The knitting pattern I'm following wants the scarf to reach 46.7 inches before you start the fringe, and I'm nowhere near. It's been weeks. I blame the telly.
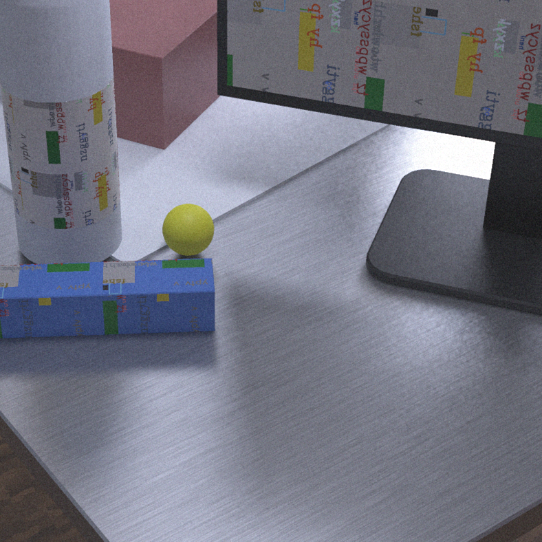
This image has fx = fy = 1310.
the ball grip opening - 1.6 inches.
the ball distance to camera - 41.7 inches.
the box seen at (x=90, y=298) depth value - 39 inches.
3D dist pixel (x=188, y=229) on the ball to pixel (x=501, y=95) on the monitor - 10.5 inches.
